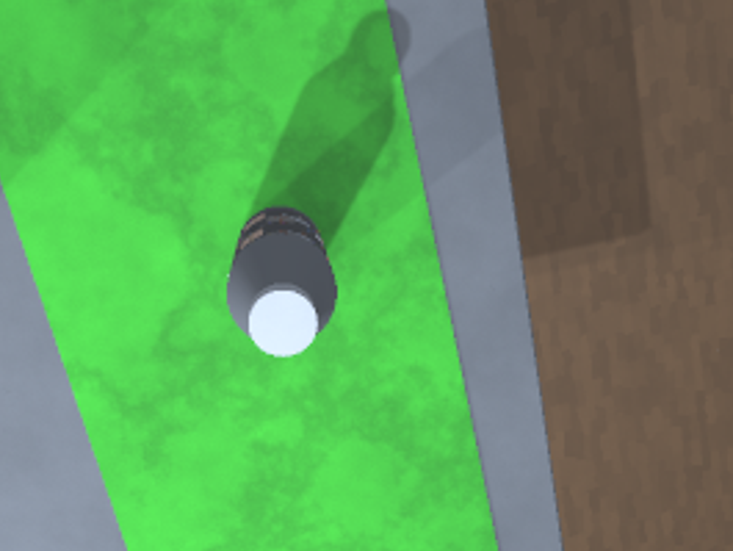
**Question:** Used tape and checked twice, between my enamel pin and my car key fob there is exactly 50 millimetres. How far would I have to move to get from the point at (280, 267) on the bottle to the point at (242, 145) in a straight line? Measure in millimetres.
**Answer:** 151

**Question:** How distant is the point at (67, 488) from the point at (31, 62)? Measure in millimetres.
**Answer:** 290

